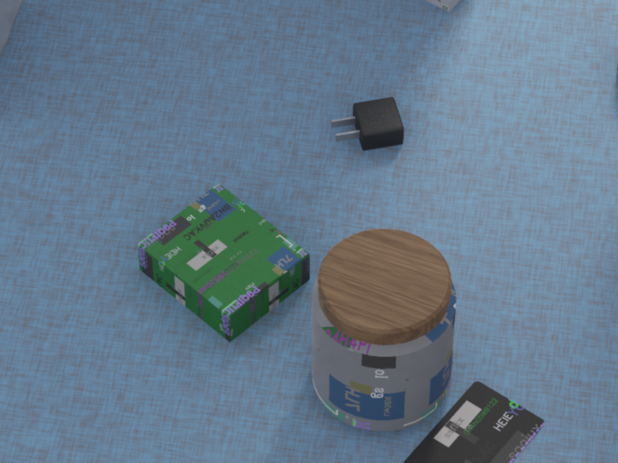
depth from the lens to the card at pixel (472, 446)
5.4 feet
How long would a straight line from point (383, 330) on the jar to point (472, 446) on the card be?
0.4 feet
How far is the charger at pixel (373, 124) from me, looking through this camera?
5.8 feet
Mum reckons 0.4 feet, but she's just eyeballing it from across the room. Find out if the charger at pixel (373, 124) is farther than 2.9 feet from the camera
yep
